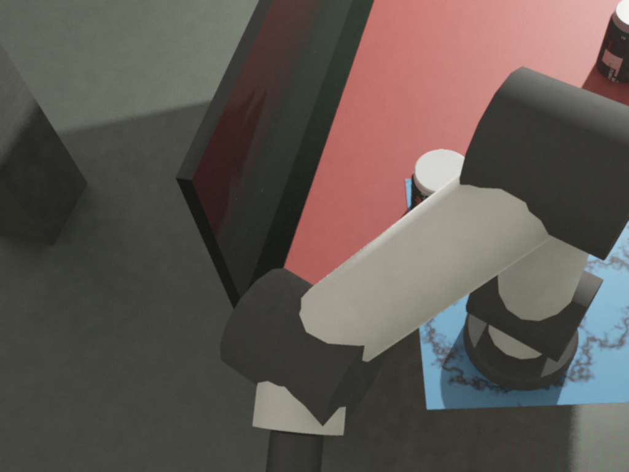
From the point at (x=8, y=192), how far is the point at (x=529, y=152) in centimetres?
157.4
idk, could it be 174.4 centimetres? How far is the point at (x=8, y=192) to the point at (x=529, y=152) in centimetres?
157.4
